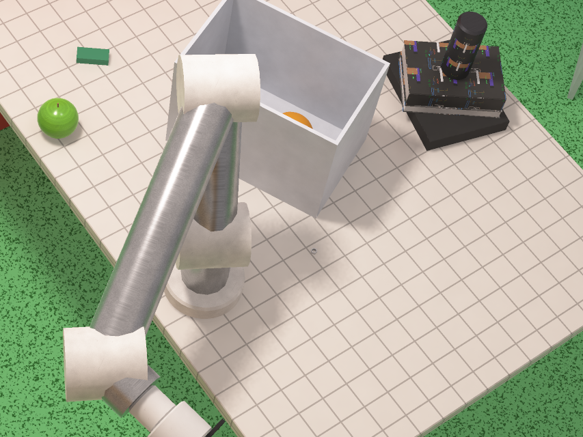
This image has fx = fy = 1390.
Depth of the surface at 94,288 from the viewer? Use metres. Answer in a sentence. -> The distance between the lens and the surface at 94,288 is 3.01 metres.
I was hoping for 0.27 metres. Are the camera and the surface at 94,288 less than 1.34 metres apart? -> no
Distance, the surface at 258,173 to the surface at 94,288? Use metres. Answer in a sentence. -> The vector from the surface at 258,173 to the surface at 94,288 has a length of 0.77 metres.
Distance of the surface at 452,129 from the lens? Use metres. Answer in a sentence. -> The z-distance from the camera to the surface at 452,129 is 2.51 metres.
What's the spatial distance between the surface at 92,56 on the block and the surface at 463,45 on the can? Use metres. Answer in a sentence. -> From the surface at 92,56 on the block to the surface at 463,45 on the can it is 0.66 metres.
